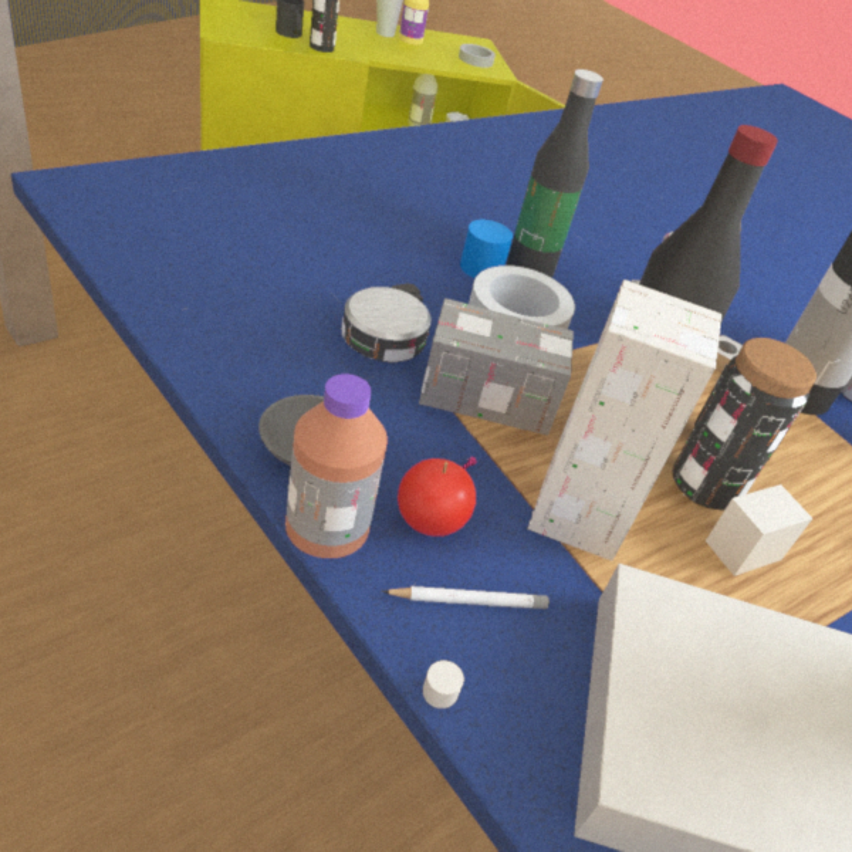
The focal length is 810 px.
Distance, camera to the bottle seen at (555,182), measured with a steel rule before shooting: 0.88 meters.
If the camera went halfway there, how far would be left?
0.44 meters
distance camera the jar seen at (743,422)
0.66 meters
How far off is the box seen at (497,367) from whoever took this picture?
0.71 meters
